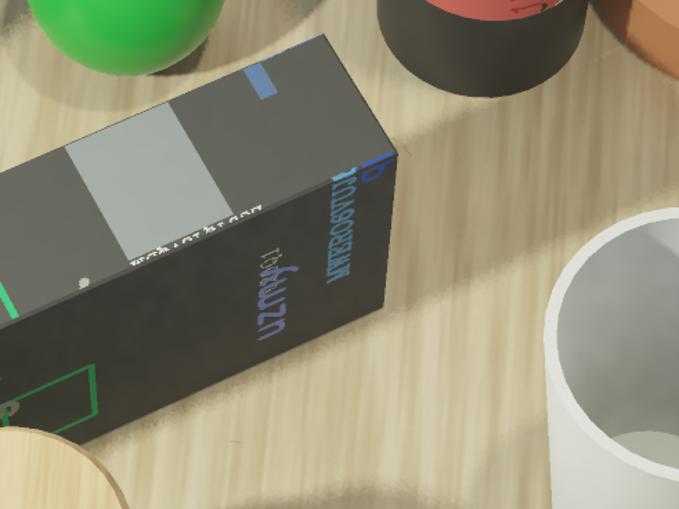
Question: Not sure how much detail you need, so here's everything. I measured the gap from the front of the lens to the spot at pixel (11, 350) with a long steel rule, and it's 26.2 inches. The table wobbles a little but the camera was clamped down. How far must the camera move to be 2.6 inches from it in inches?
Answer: 23.6 inches

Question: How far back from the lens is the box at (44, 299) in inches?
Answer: 25.9 inches

